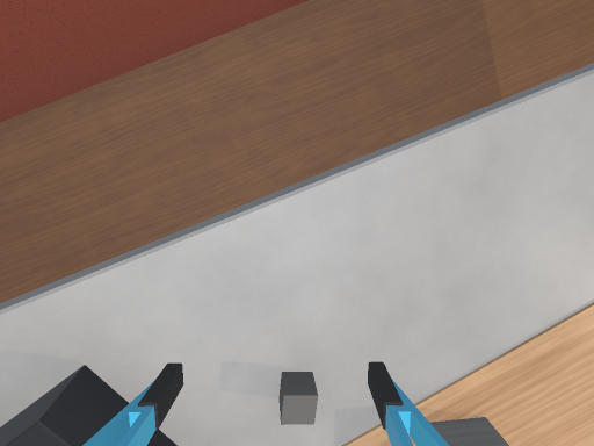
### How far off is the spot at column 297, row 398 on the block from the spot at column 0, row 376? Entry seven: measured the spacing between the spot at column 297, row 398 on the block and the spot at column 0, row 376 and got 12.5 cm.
12.5 cm.

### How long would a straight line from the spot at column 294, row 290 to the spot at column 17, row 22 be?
39.6 cm.

